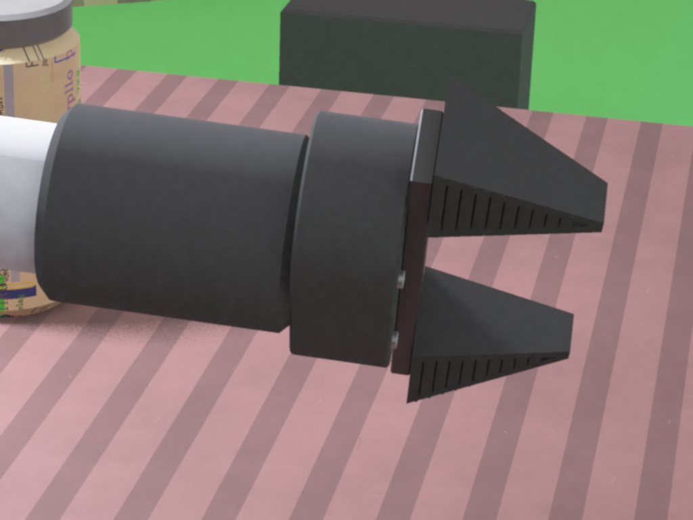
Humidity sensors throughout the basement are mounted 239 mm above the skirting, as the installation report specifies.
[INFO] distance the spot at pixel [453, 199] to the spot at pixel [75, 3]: 3950 mm
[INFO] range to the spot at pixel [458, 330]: 601 mm
